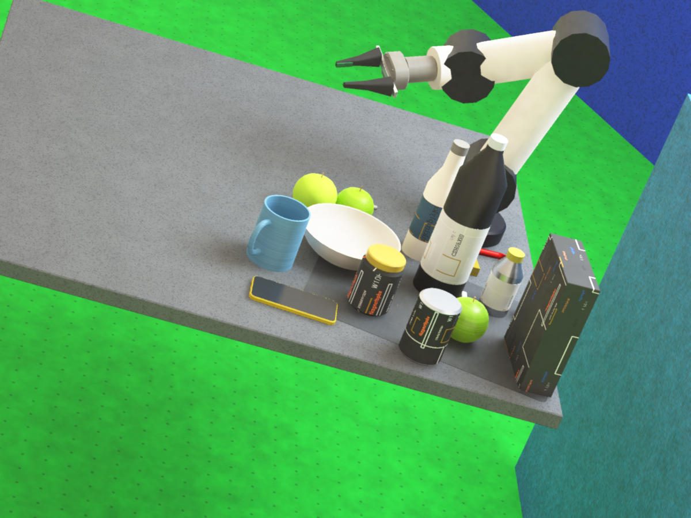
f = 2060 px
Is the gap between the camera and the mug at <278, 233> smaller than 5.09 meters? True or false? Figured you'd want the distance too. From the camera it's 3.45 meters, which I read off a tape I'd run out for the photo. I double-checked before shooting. True
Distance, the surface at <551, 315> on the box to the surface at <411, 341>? 0.23 meters
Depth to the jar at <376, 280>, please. 3.43 meters
